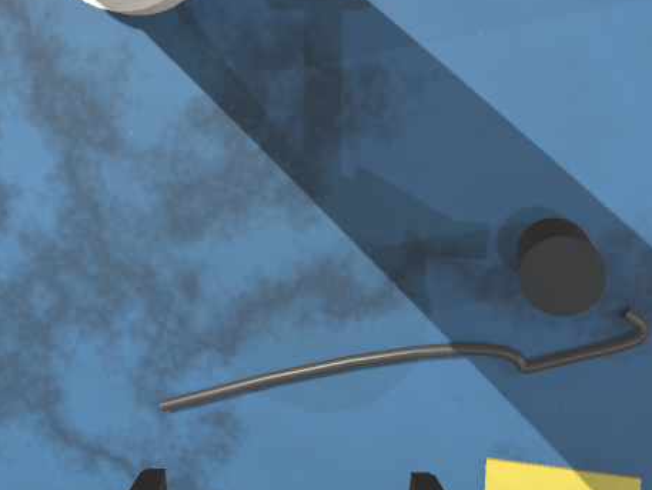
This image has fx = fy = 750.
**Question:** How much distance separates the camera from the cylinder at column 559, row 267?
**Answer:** Maybe 29.8 cm.

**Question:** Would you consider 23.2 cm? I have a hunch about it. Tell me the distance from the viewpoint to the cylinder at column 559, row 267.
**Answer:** Approximately 29.8 cm.

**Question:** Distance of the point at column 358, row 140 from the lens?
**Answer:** Roughly 35.2 cm.

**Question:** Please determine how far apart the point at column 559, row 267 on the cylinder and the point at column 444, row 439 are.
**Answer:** I'd say 11.7 cm.

